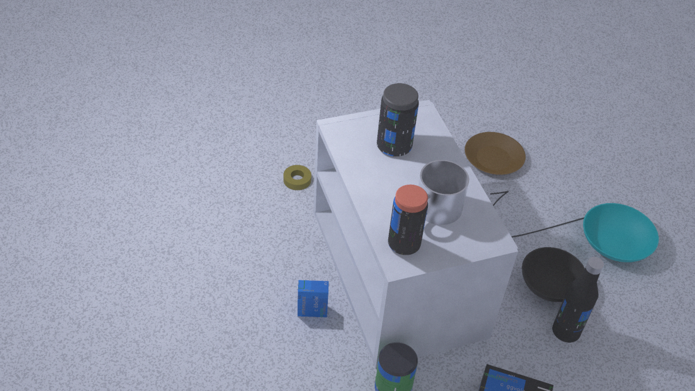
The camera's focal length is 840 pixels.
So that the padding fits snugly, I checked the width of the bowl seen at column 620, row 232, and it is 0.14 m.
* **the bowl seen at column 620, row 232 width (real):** 0.14 m.
